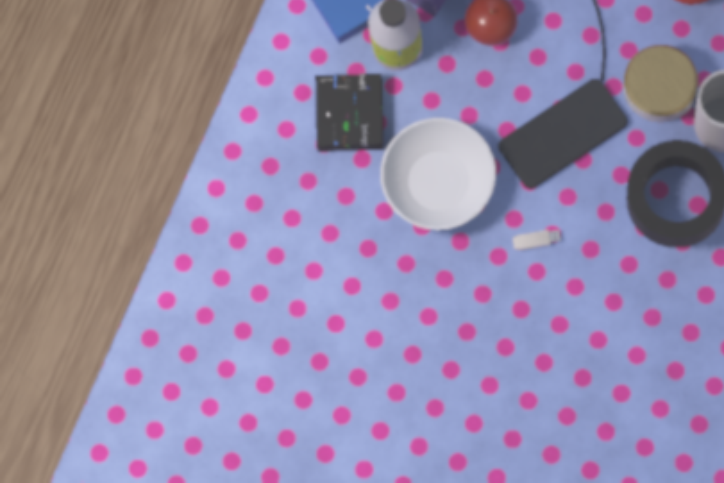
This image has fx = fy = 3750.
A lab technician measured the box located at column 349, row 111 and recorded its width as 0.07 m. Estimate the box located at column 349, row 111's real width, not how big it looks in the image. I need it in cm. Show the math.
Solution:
Real size = 7.0 cm, as given
So the width is 7.0 cm.
